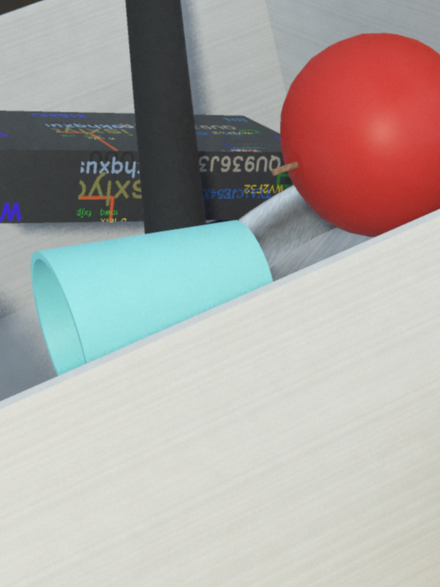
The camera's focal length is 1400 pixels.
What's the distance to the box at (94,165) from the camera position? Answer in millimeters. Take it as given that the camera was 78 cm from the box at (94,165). 780 millimeters.
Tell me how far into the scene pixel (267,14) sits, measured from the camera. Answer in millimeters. 975 millimeters.
